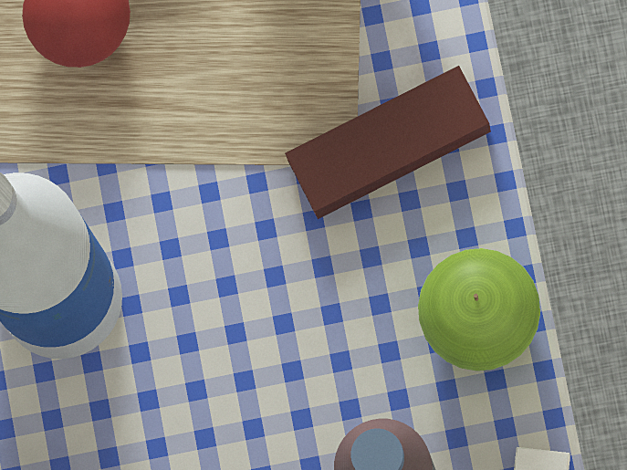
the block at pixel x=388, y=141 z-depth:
2.7 m.
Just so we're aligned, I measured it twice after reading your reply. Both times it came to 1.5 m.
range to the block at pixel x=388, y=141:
1.5 m.
